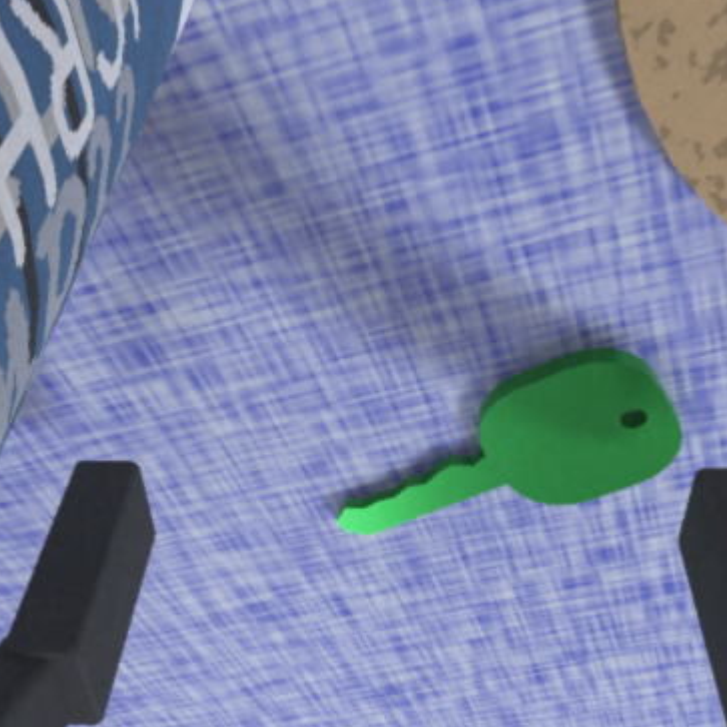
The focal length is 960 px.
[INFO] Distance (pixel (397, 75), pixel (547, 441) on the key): 61mm
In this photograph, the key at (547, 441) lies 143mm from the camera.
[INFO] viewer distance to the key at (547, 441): 143mm
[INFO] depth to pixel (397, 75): 108mm
